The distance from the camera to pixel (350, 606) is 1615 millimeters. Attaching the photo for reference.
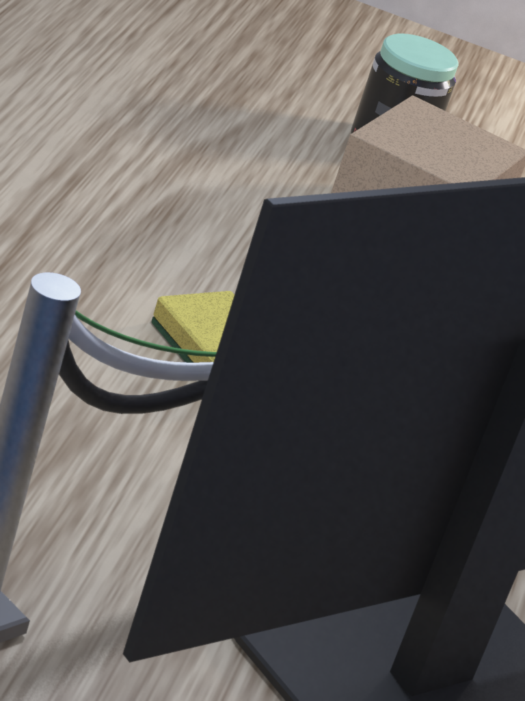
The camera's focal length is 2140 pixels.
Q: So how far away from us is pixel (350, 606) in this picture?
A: 1615 millimeters
